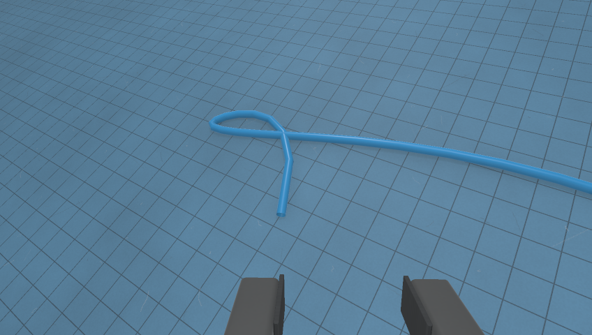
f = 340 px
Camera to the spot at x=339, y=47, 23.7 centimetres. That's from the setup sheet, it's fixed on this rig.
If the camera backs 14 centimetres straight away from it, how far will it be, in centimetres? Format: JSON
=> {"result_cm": 37.7}
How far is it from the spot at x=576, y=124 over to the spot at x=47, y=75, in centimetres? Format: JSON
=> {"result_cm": 38.2}
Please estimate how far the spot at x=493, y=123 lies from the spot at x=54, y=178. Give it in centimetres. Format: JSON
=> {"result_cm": 26.5}
